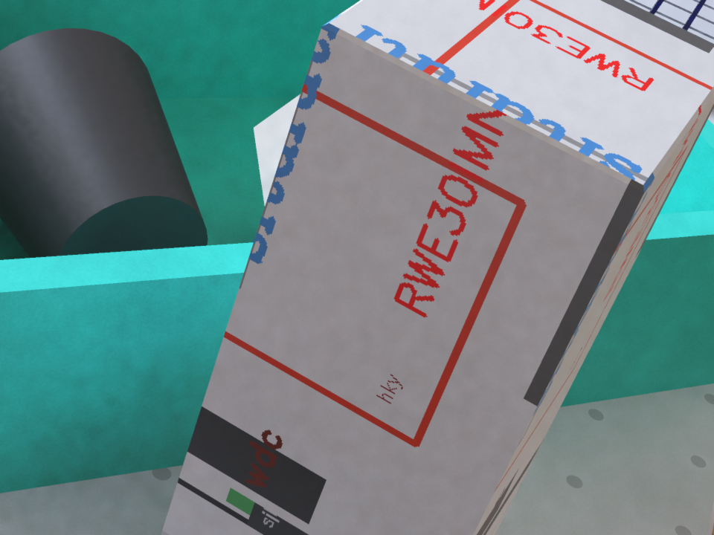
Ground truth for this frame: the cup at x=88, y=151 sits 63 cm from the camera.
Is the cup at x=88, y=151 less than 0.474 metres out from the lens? no
